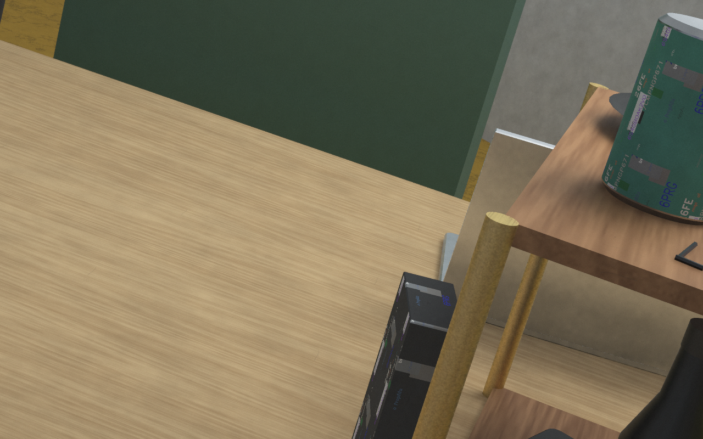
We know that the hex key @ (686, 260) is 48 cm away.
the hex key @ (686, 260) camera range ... 48 cm.
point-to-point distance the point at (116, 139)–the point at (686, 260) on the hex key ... 79.6 cm.
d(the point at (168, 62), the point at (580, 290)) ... 81.3 cm.
